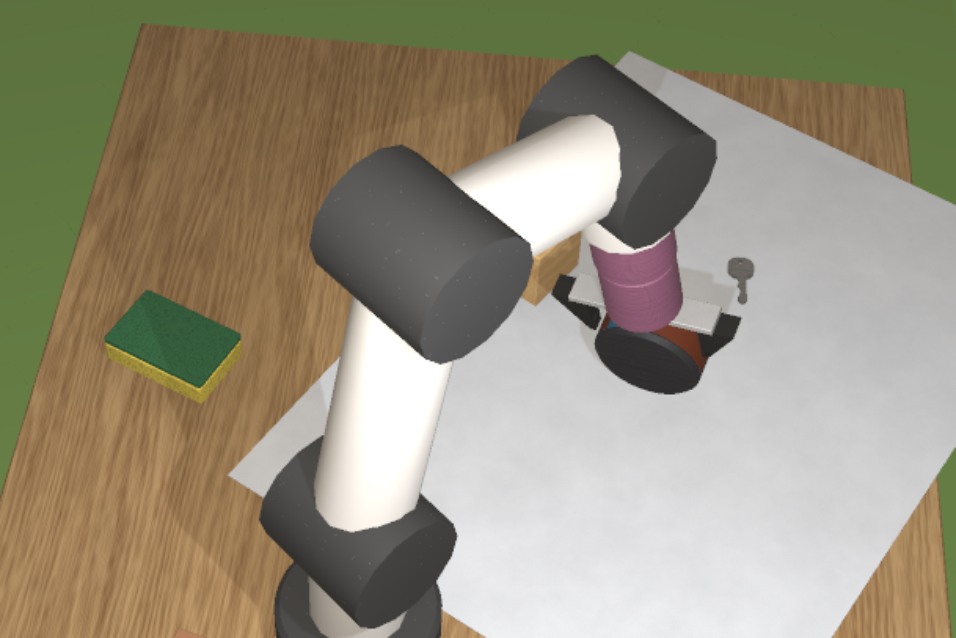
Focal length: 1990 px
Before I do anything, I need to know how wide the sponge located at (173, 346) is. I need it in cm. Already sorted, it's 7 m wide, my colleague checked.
I think there's been a mix-up: it looks like 7 cm, not 7 m.
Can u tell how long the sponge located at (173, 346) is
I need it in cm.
I'd say 10 cm.
